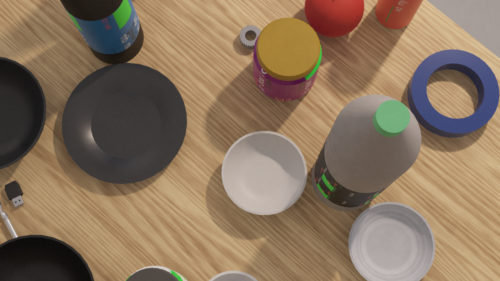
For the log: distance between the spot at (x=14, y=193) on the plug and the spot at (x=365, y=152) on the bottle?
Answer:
Roughly 485 millimetres.
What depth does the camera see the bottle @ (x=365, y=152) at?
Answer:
It's 655 millimetres away.
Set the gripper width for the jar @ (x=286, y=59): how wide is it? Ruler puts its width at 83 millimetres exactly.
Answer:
83 millimetres wide.
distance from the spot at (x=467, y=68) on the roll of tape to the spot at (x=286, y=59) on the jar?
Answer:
Straight line: 256 millimetres.
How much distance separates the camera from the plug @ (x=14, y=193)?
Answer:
The camera is 899 millimetres from the plug @ (x=14, y=193).
